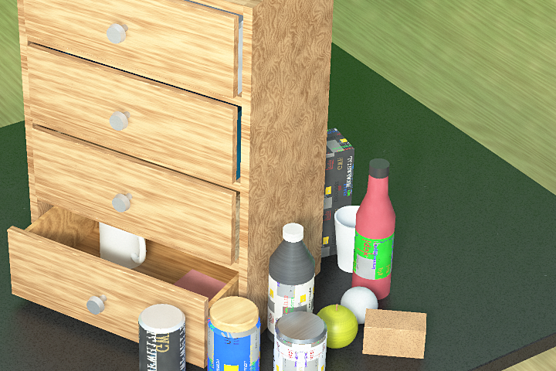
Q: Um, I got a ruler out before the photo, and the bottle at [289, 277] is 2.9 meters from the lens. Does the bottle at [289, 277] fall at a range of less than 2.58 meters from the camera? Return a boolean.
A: False
